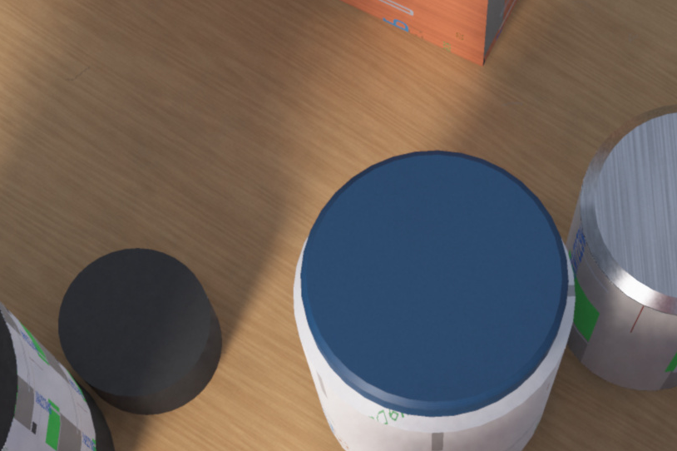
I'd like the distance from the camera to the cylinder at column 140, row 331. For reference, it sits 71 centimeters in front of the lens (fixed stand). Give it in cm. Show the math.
Depth ≈ 71.0 cm (as stated)
There's nothing to calculate: the depth is 71.0 cm.
